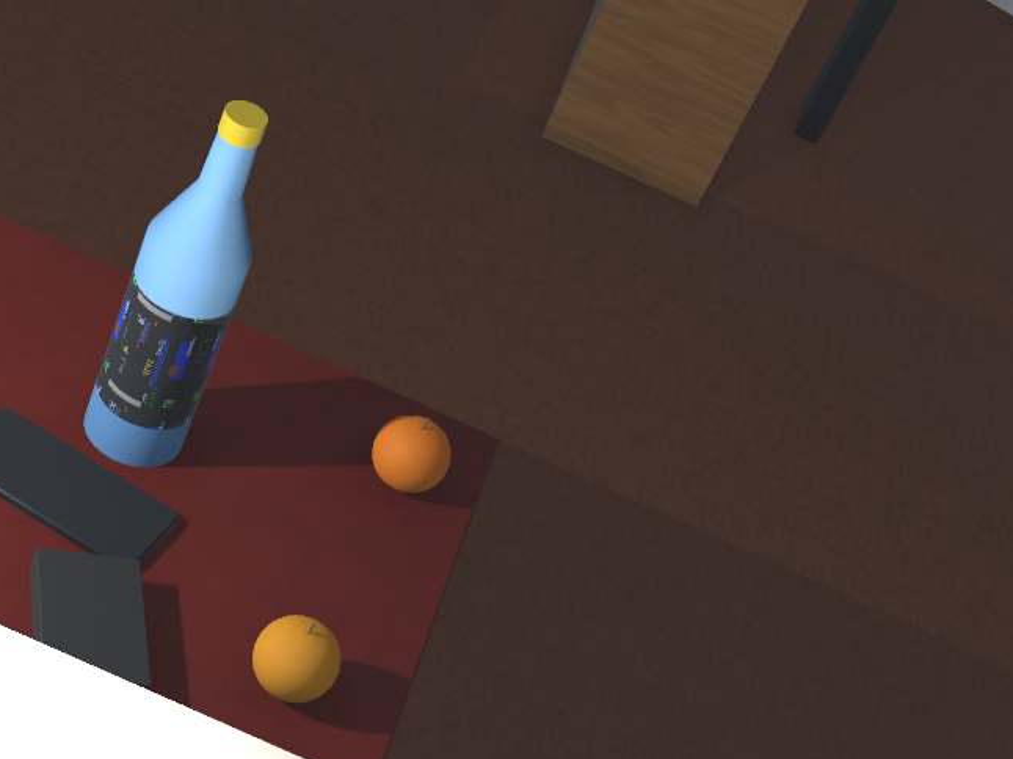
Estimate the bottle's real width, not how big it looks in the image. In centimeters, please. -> My estimate is 7 cm.
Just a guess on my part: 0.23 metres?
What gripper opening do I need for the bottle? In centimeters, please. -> It's about 7 cm across.
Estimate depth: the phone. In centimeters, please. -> Approximately 163 cm.
